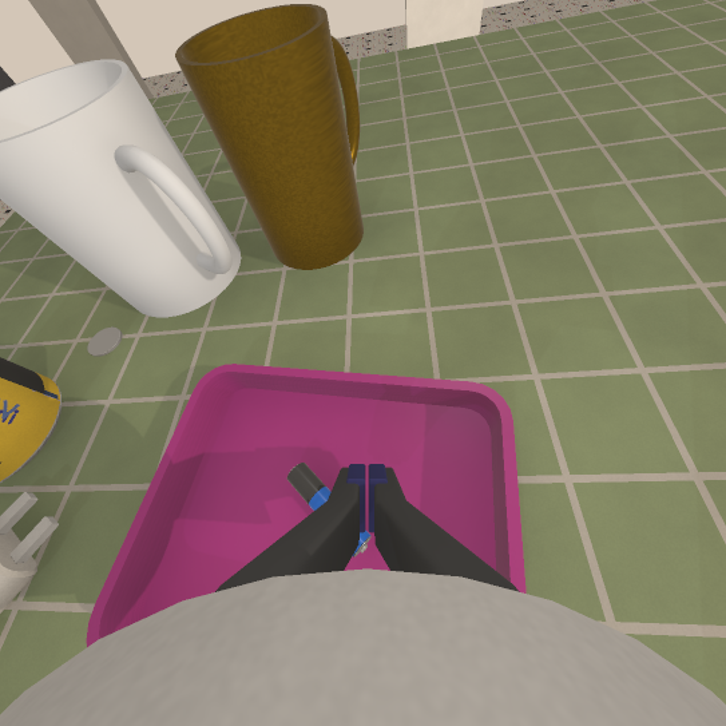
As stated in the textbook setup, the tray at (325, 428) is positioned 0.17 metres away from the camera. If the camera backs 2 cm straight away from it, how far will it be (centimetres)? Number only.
19

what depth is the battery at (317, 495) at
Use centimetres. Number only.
14.2

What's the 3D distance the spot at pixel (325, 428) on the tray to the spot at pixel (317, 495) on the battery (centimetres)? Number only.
3.8

